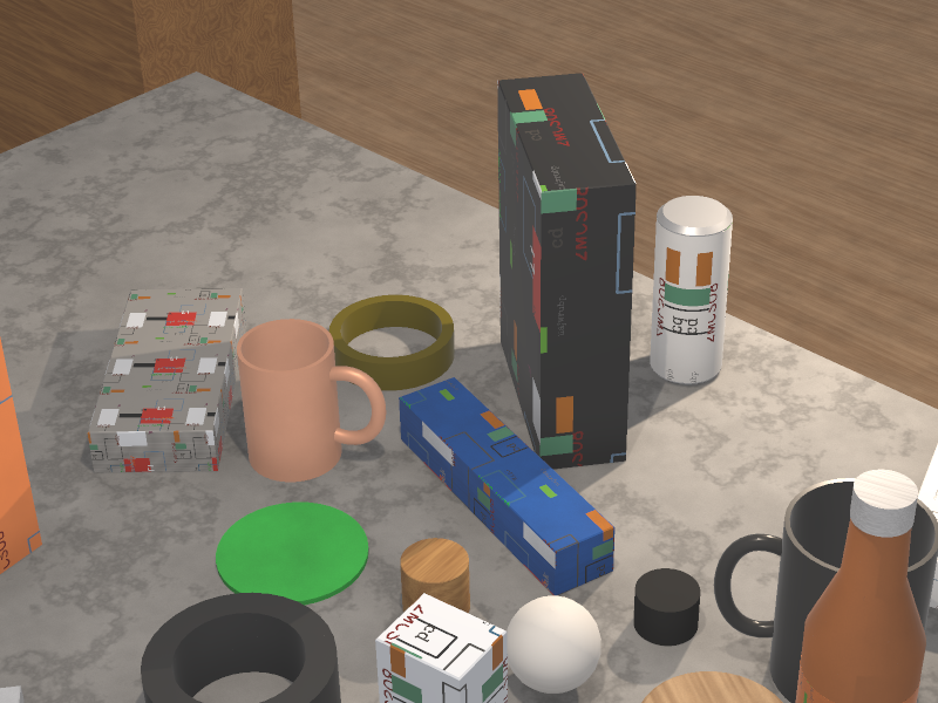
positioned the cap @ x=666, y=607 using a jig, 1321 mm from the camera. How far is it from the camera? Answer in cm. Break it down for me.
Depth = 132.1 cm (from the question)
So the depth is 132.1 cm.
